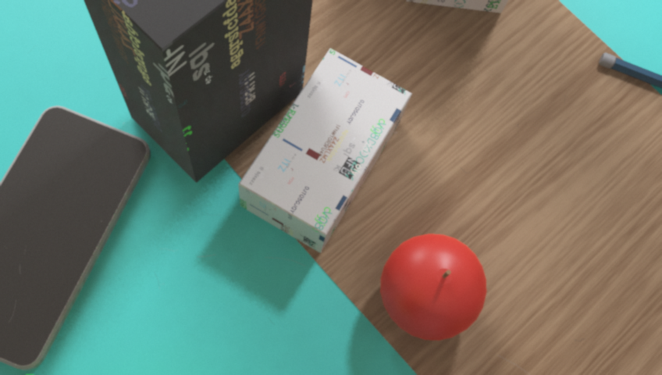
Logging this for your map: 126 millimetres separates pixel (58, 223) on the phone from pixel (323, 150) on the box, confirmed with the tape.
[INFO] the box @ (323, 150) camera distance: 325 millimetres.
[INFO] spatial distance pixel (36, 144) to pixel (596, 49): 294 millimetres.
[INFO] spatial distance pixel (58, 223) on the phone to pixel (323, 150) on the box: 126 millimetres.
